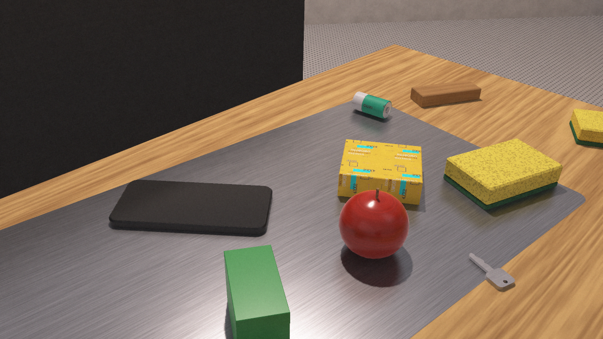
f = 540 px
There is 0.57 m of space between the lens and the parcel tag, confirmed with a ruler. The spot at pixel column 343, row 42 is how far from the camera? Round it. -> Approx. 2.86 m.
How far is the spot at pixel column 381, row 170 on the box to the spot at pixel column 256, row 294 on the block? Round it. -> Approx. 0.25 m.
